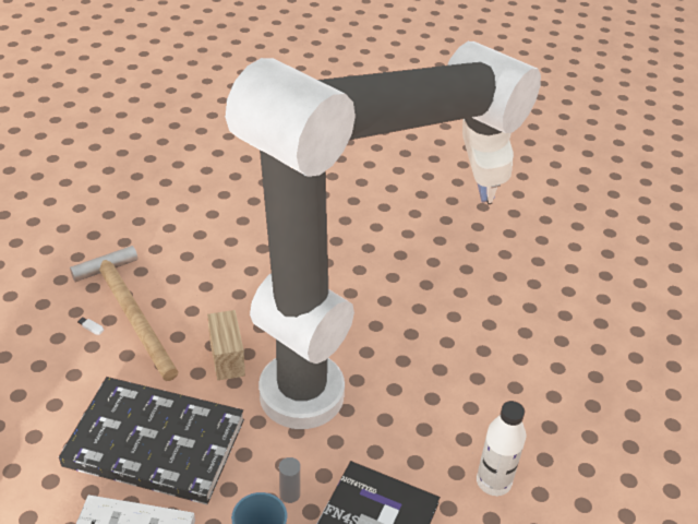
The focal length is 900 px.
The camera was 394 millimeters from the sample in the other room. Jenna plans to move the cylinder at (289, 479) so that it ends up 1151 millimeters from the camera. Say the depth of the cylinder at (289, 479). 1182 millimeters
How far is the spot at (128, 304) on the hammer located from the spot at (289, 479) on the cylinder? 438 millimeters
